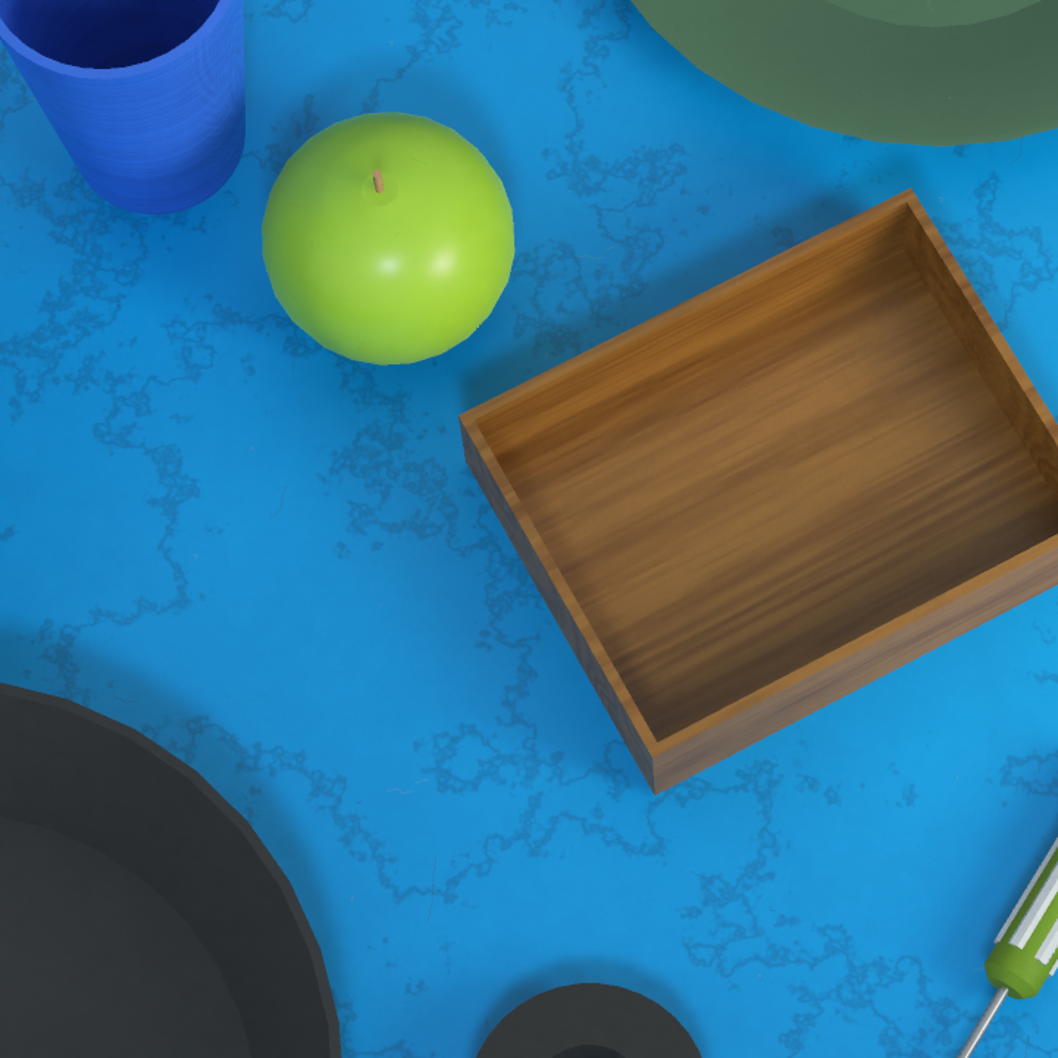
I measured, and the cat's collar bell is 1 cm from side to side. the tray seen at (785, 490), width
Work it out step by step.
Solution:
Depth ≈ 122.9 cm
Edges: (550, 609), (1018, 363)
Apparent span = sqrt((1018 - 550)^2 + (609 - 363)^2) = 529 px
Focal length ≈ 4300 px
Actual span = depth * apparent span / focal length = 122.9 * 529 / 4300 = 15.1 cm
